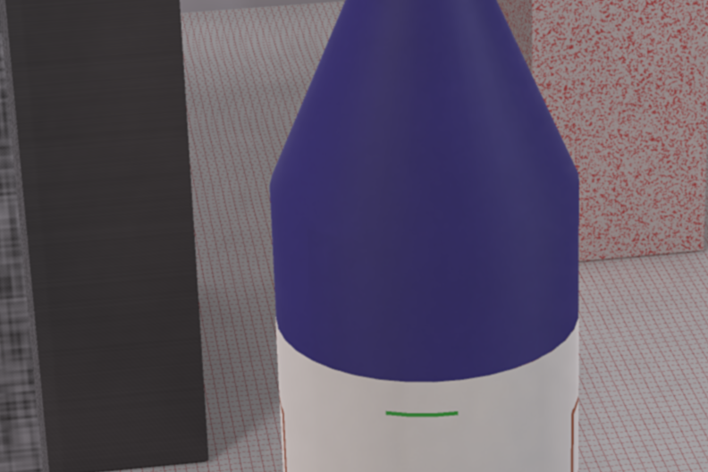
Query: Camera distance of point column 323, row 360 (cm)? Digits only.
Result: 62.9
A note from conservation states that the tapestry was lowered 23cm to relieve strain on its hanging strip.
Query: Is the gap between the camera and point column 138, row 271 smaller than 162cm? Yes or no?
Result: no
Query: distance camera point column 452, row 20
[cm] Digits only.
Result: 60.5
